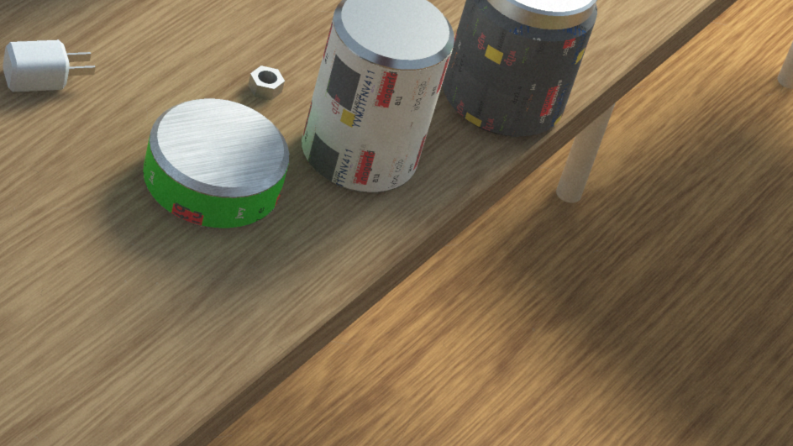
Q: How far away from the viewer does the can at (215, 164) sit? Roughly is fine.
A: ~1.5 m.
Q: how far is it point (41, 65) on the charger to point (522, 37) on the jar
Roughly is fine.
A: ~0.3 m.
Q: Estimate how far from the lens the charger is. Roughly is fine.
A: ~1.5 m.
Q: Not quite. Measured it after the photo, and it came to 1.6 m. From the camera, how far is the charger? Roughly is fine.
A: 1.6 m.
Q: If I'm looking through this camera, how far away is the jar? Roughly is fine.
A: ~1.6 m.
